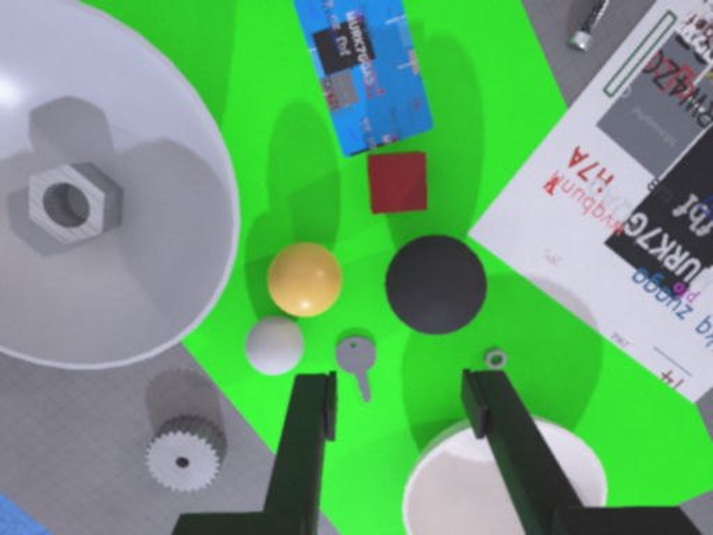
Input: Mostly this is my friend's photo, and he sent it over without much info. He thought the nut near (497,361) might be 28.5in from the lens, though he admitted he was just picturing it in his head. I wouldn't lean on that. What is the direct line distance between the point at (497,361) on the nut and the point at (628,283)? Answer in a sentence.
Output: The point at (497,361) on the nut and the point at (628,283) are 3.8in apart.
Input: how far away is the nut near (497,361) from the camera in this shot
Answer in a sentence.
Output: The range from the camera to the nut near (497,361) is 11.1in.
